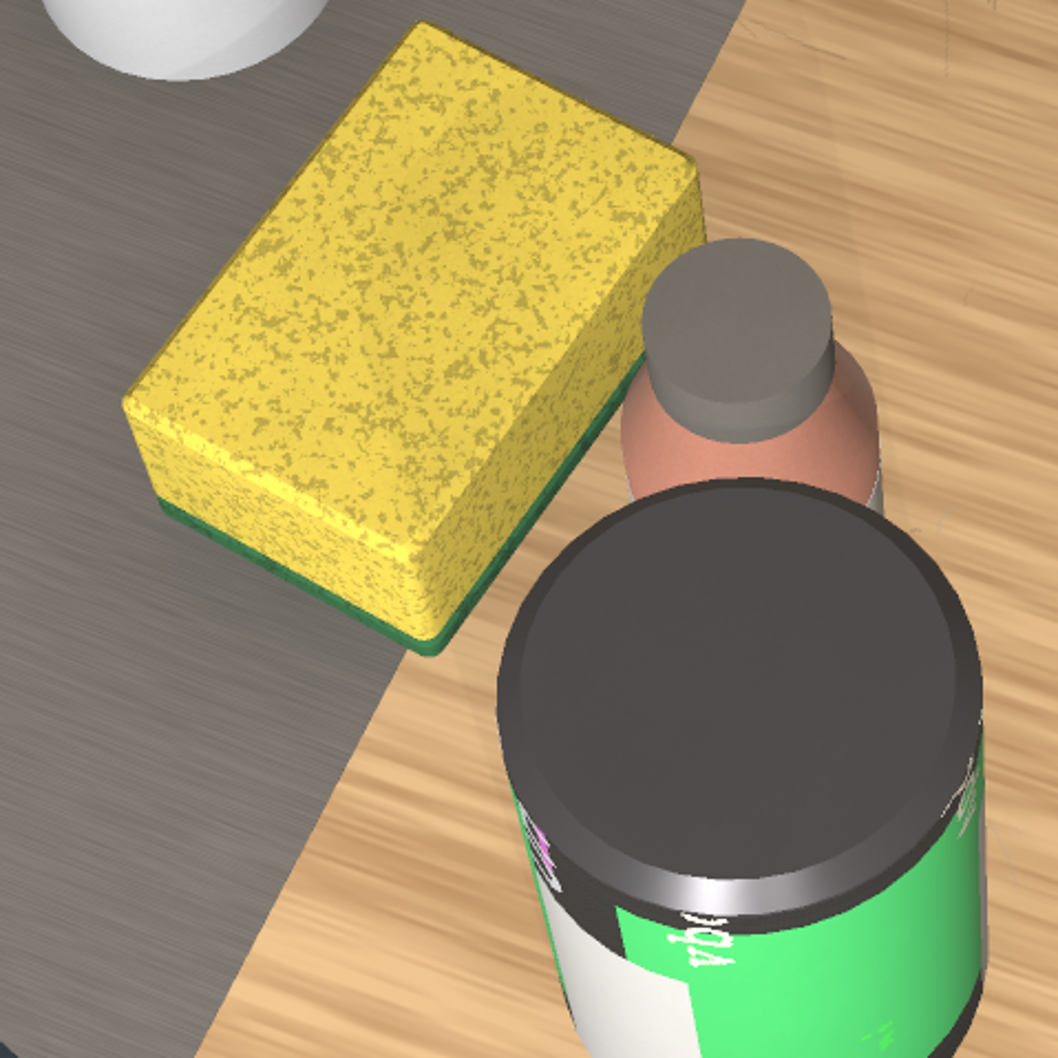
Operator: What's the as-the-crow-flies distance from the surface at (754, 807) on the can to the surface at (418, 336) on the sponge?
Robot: 155 mm
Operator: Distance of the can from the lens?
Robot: 665 mm
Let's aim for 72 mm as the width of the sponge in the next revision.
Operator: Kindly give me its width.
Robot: 71 mm
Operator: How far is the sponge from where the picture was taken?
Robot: 778 mm
